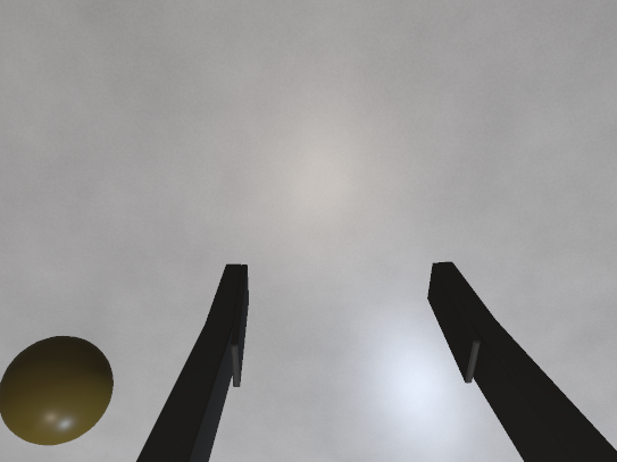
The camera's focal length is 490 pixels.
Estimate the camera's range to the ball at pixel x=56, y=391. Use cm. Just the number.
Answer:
18.6
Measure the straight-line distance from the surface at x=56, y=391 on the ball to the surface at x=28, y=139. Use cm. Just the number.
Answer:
9.5
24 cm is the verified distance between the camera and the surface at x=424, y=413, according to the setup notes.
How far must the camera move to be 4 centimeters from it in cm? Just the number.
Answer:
20
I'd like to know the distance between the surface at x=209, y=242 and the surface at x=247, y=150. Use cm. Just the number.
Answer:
4.2
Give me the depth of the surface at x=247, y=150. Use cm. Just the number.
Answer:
18.2
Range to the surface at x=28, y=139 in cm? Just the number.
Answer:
18
